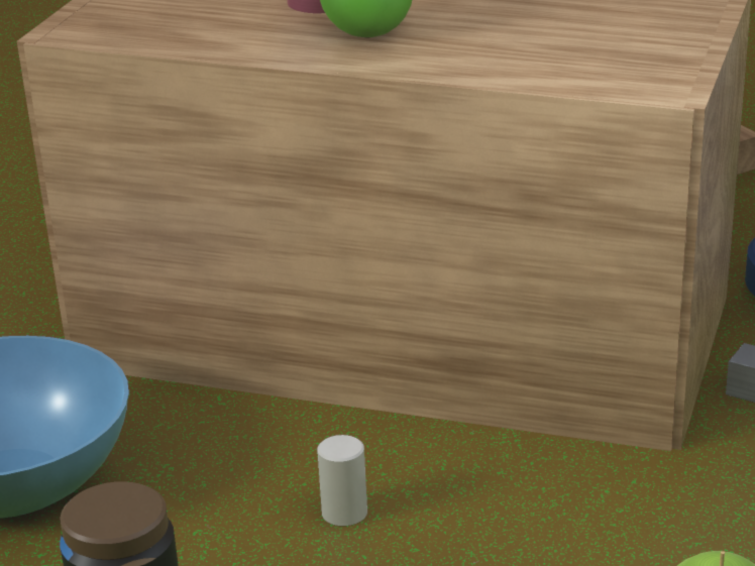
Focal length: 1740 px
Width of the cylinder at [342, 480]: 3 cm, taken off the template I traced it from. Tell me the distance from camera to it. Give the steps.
Physical span = 3.0 cm (your figure)
Edge pixels: (320, 482), (364, 479)
Apparent span = sqrt((364 - 320)^2 + (482 - 479)^2) = 44 px
Depth = focal length * physical span / apparent span = 1740 * 3.0 / 44 = 118.6 cm
